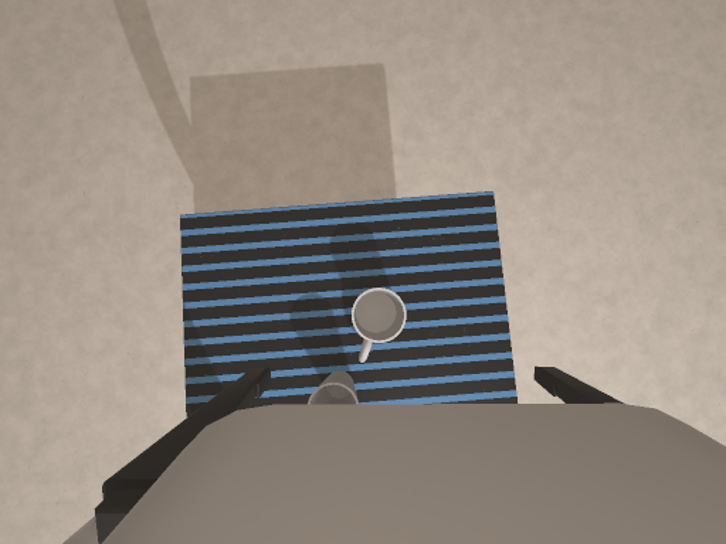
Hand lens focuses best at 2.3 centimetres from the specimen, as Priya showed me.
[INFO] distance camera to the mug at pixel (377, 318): 52.4 centimetres
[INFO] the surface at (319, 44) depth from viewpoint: 128.2 centimetres
